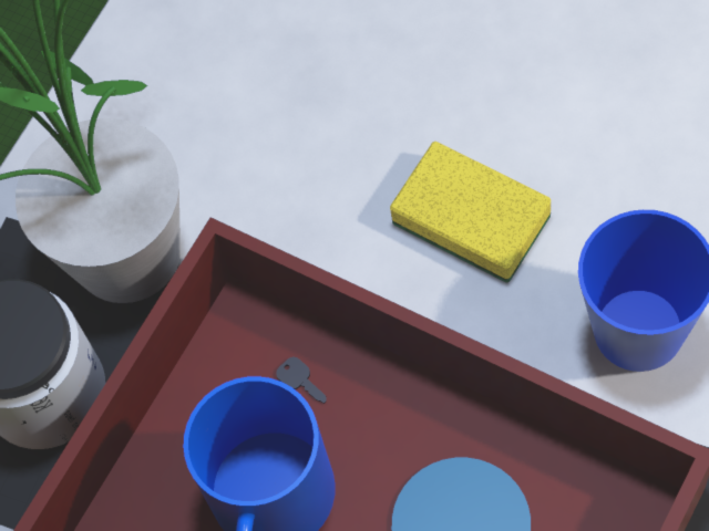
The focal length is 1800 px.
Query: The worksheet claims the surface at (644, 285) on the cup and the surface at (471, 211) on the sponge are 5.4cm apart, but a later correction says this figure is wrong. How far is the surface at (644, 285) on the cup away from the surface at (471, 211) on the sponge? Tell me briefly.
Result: Estimated: 13.4cm.
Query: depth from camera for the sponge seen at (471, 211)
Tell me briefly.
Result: Maybe 129.4cm.
